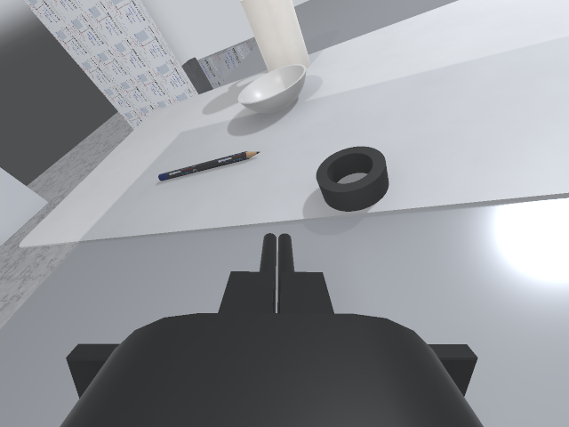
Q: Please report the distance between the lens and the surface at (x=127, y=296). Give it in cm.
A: ~21.8 cm
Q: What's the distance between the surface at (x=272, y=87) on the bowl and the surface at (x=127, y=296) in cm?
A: ~31.2 cm
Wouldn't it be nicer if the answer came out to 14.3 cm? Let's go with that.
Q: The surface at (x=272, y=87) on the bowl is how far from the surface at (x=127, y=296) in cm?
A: ~31.2 cm
